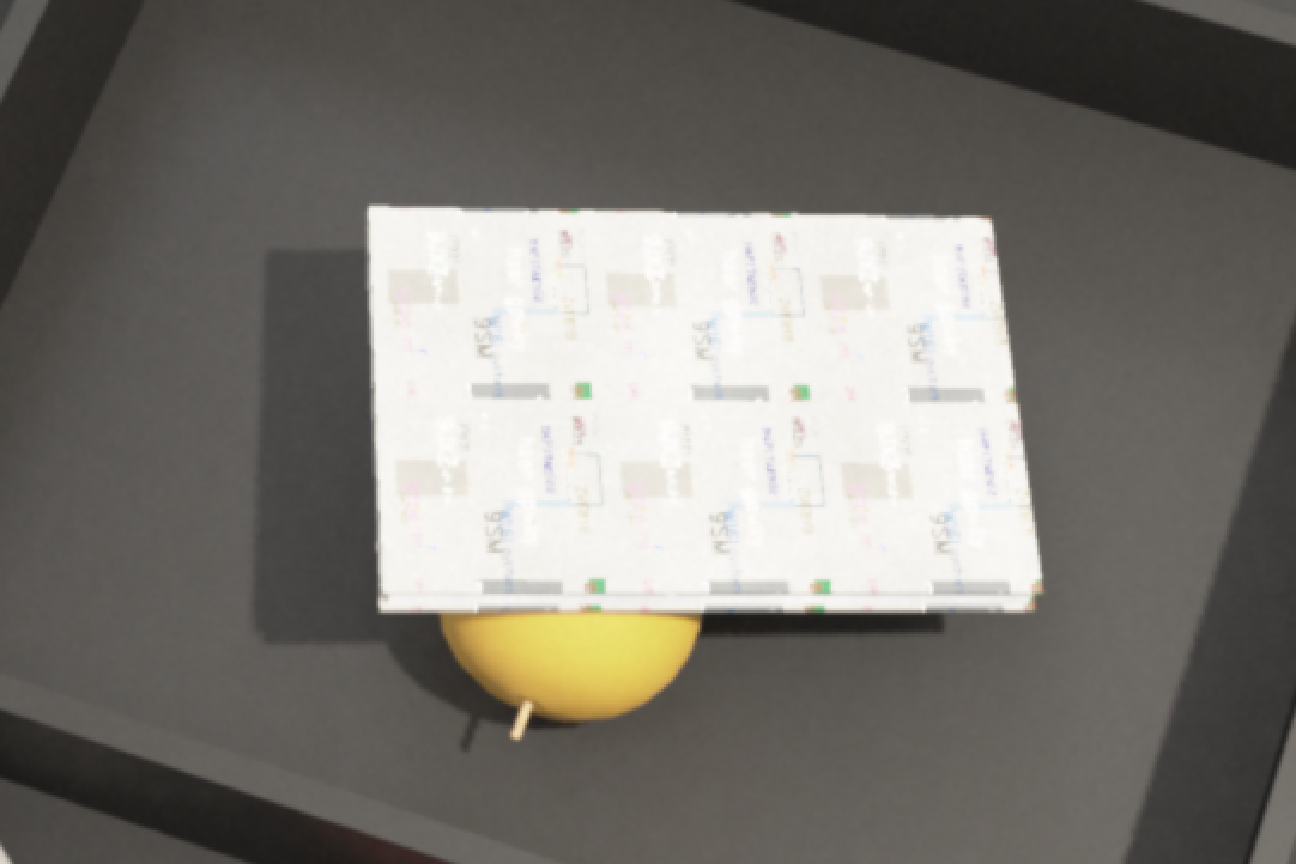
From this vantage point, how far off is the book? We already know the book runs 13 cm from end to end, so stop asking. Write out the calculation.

Real size ≈ 13.0 cm (as stated)
Edge pixels: (374, 409), (1016, 409)
Size in pixels = 1016 - 374 = 642 px
Focal length ≈ 3870 px
Depth = focal length × real size / size in pixels = 3870 × 13.0 / 642 = 78.4 cm
